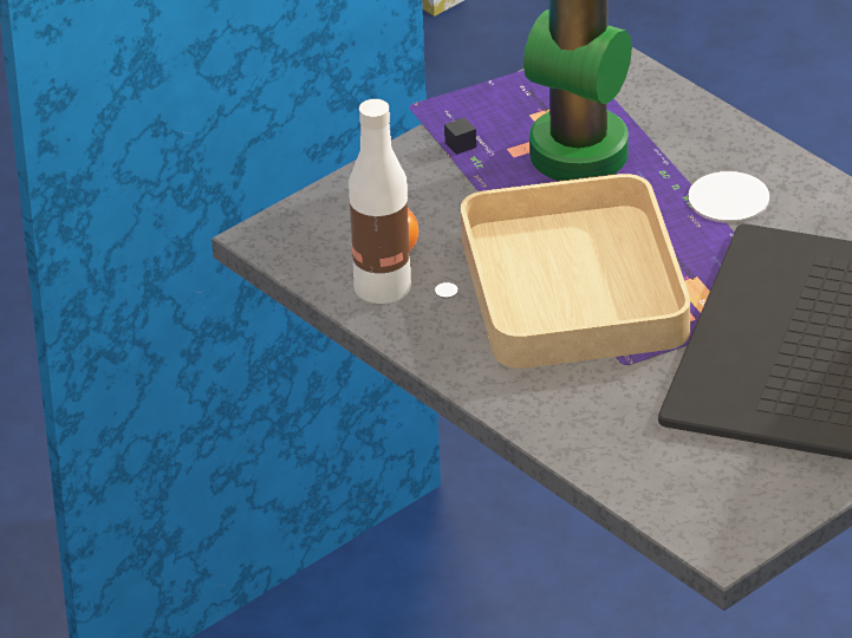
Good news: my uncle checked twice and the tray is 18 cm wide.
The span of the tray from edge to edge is 18 cm.
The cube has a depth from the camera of 380 cm.
